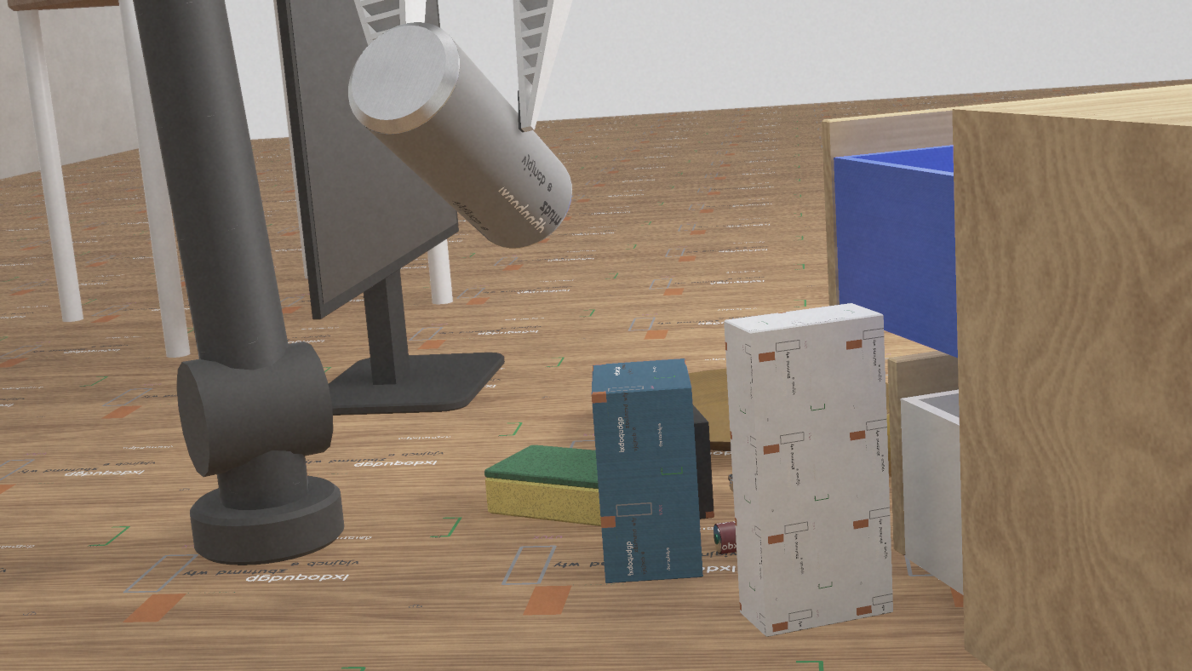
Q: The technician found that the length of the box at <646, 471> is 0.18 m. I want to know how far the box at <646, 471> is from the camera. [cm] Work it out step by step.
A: Physical size = 18.0 cm (your figure)
Endpoints: (639, 362), (654, 580)
Apparent size = √((654 - 639)² + (580 - 362)²) = 219 px
Focal length ≈ 1500 px
Depth = focal length · physical size / apparent size = 1500 · 18.0 / 219 = 123.3 cm
